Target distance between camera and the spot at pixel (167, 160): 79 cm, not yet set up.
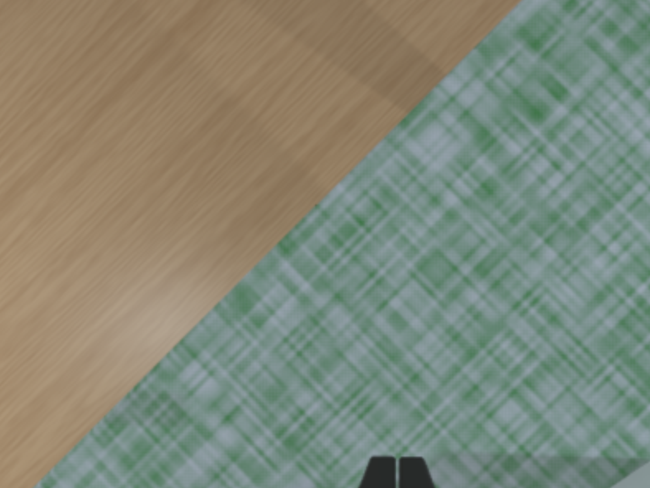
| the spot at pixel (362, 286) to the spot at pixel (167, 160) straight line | 87 cm |
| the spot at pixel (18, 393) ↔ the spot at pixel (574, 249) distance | 117 cm |
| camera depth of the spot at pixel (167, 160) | 97 cm |
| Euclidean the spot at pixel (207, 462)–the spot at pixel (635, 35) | 31 cm |
